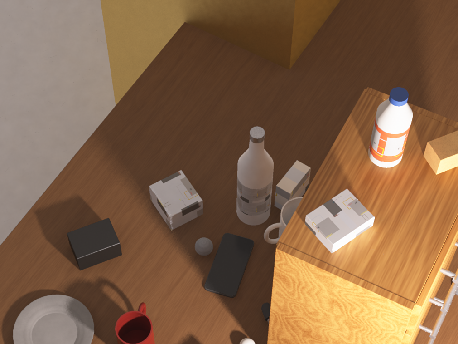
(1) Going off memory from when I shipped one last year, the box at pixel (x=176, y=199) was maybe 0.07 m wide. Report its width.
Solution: 0.09 m
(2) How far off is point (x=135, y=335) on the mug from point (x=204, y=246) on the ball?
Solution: 0.24 m or so.
